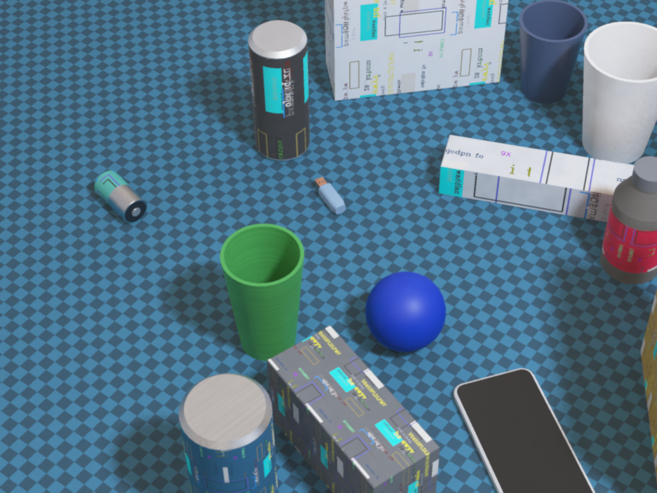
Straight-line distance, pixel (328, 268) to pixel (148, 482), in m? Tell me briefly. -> Just about 0.262 m.
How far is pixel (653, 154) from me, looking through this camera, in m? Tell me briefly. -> Roughly 1.273 m.
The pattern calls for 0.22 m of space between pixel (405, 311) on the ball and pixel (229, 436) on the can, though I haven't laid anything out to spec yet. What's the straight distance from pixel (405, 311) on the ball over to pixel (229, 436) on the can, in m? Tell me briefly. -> Close to 0.217 m.
